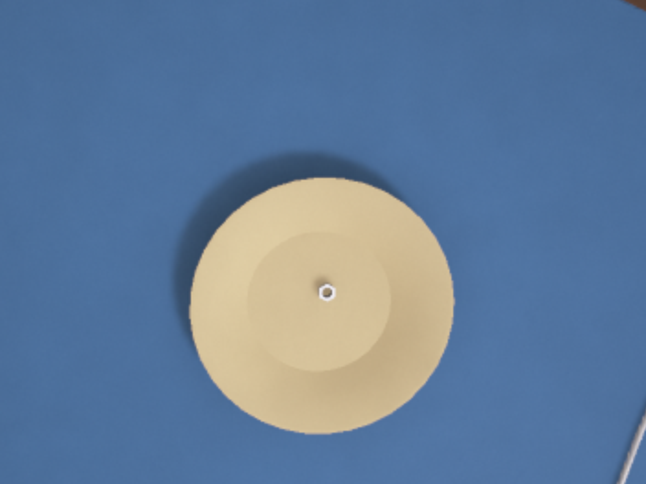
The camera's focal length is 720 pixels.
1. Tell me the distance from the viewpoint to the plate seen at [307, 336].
45.9 cm
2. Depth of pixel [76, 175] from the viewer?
42 cm
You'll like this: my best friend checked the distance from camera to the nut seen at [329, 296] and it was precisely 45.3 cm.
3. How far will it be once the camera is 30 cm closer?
15.3 cm
